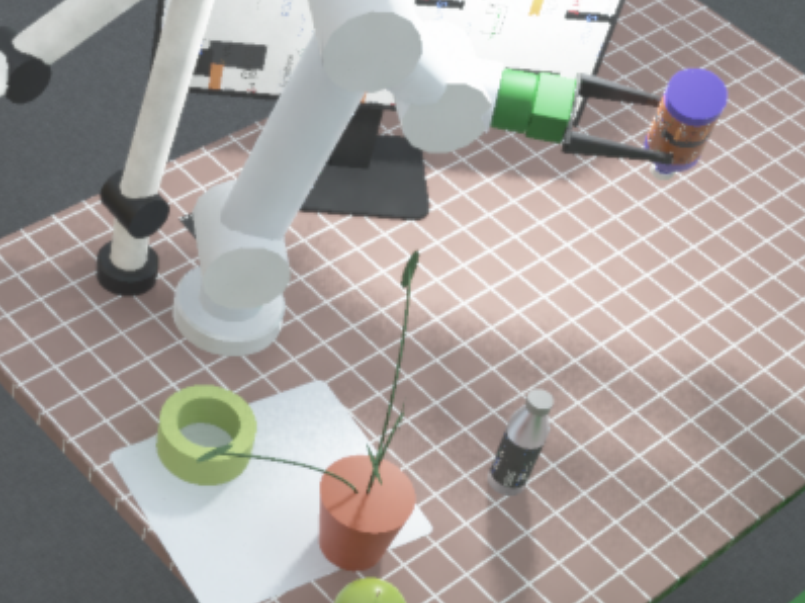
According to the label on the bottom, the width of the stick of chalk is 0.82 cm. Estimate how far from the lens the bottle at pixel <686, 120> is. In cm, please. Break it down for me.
Real span ≈ 6.4 cm
Opposite edges: (657, 112), (708, 137)
Span in pixels = √((708 - 657)² + (137 - 112)²) = 57 px
Focal length ≈ 1640 px
Depth = focal length · real span / span in pixels = 1640 · 6.4 / 57 = 184.1 cm
